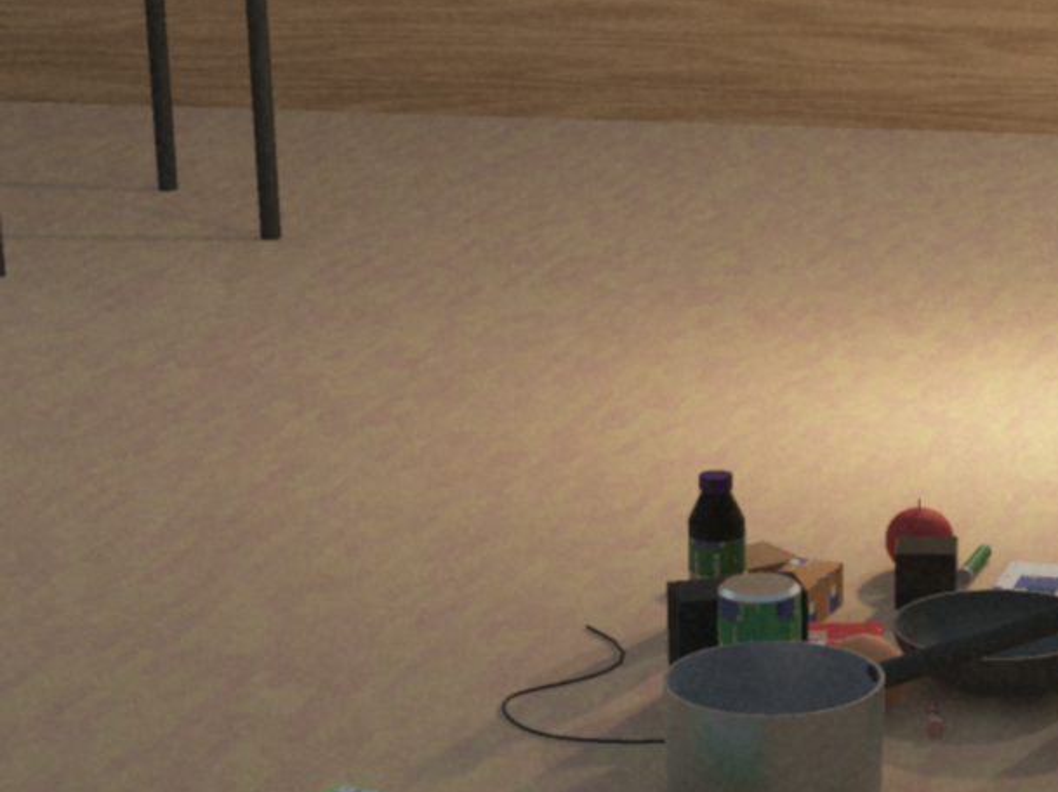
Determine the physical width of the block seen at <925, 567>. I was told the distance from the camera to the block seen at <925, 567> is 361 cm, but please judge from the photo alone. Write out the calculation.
Distance ≈ 304.4 cm
Opposite edges: (895, 572), (956, 572)
Size in the image = 956 - 895 = 61 px
Focal length ≈ 3440 px
Actual size = distance * size in the image / focal length = 304.4 * 61 / 3440 = 5.4 cm
